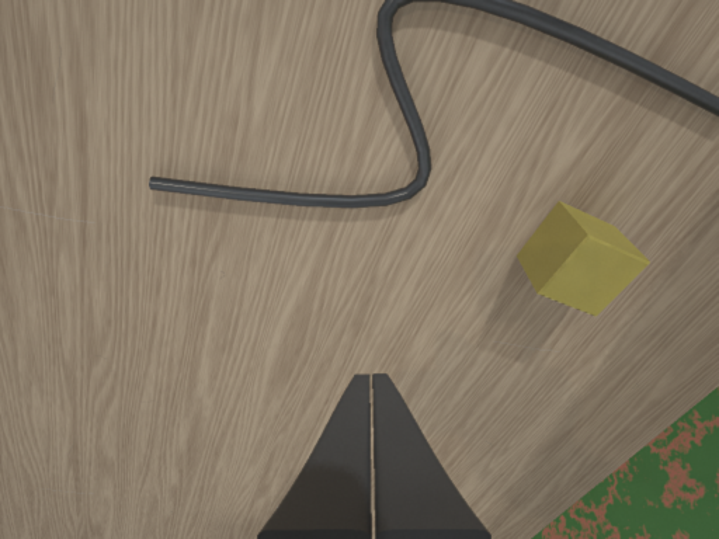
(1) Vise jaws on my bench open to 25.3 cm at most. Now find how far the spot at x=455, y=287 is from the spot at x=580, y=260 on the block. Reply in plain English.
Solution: The distance is about 7.5 cm.
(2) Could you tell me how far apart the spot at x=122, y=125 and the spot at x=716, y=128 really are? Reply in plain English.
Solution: That's roughly 28.7 cm.
